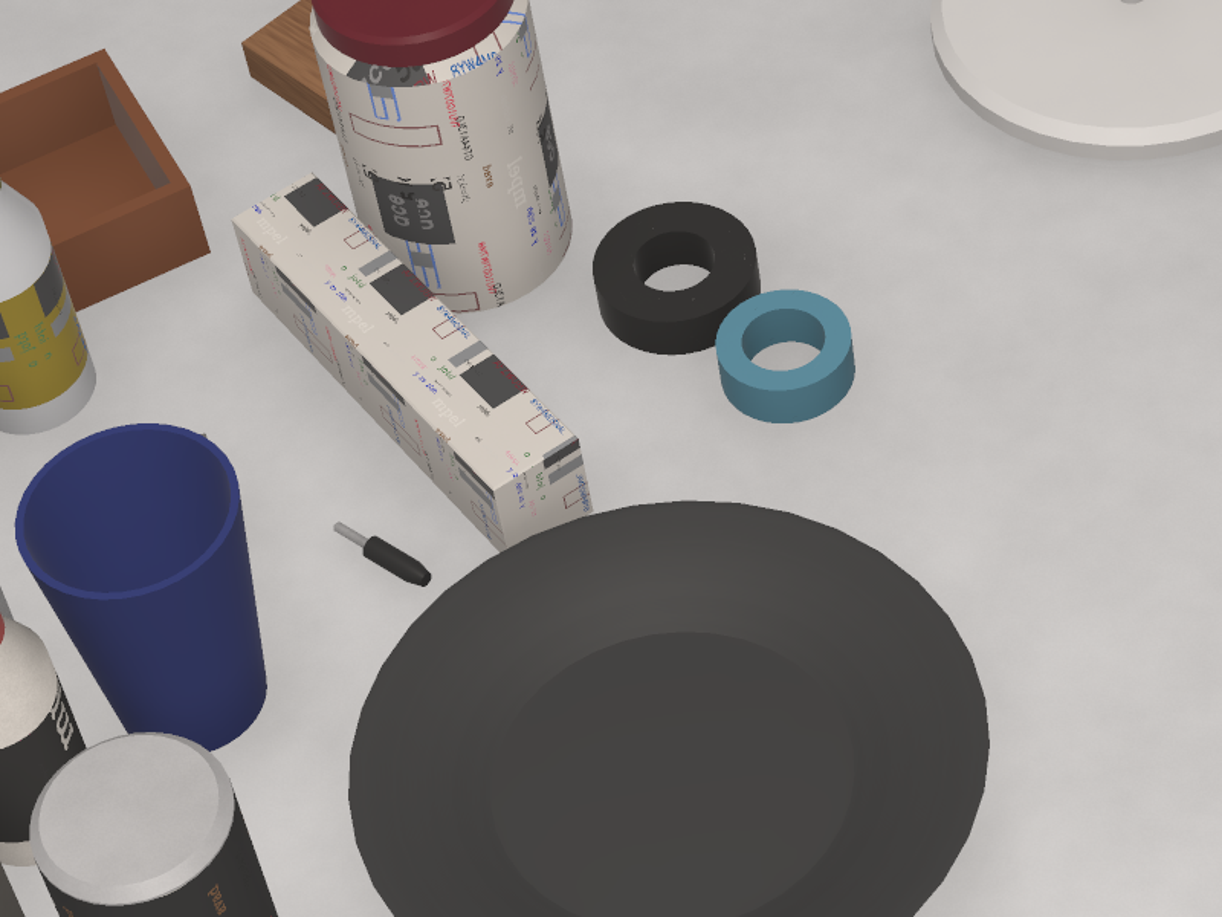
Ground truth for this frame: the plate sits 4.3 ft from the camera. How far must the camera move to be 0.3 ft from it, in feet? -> 4 ft.
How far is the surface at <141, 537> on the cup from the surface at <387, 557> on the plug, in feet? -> 0.3 ft.
